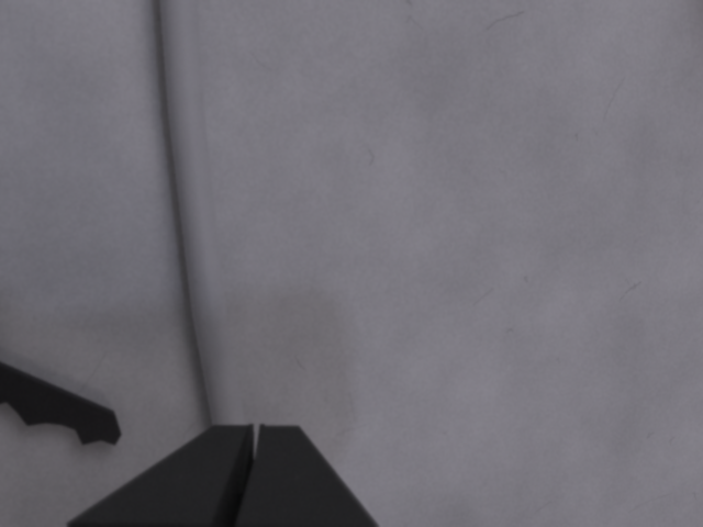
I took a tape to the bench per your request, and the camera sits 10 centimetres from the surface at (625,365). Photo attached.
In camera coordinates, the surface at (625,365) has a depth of 10 centimetres.
